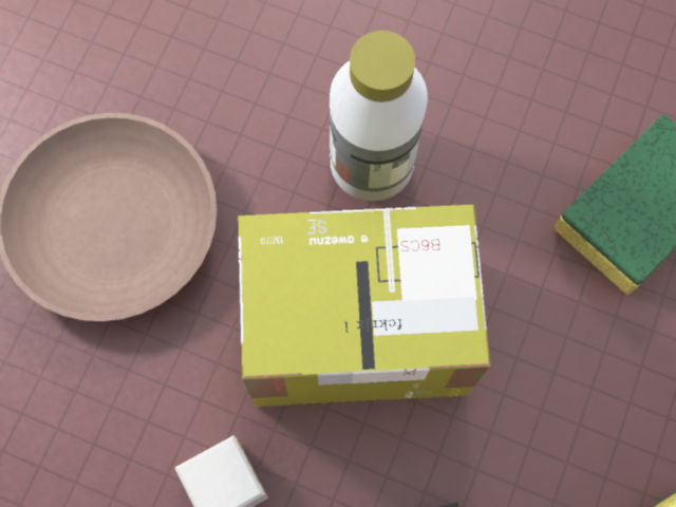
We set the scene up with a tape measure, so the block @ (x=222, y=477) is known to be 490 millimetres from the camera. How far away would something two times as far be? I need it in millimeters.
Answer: 980 millimetres
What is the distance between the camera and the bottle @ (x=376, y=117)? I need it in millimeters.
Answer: 476 millimetres
